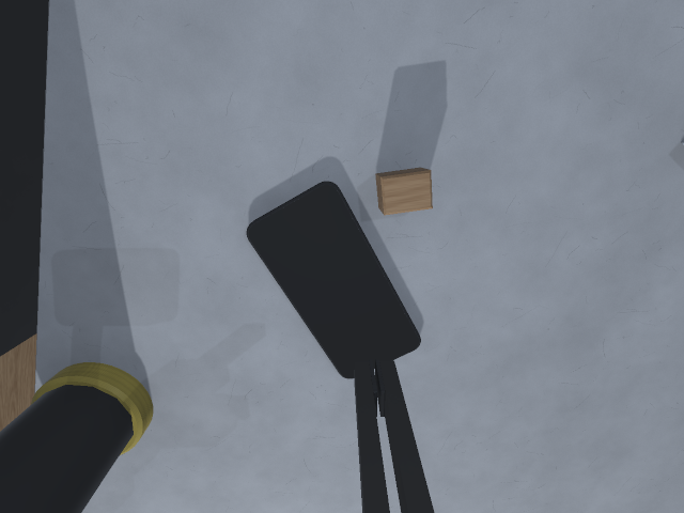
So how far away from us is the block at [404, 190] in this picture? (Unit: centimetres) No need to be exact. 20
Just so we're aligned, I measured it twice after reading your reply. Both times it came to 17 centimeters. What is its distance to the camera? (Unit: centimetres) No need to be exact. 17
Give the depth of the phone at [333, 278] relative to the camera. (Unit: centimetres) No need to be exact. 20
